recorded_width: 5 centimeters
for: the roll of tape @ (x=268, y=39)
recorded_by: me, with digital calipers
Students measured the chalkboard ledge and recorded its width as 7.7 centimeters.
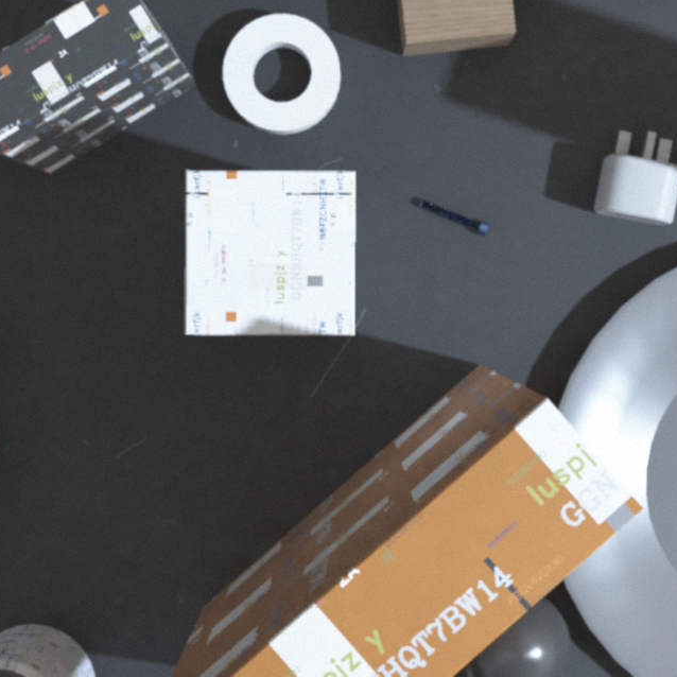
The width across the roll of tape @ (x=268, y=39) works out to 5 centimeters.
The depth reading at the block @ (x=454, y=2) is 71 centimeters.
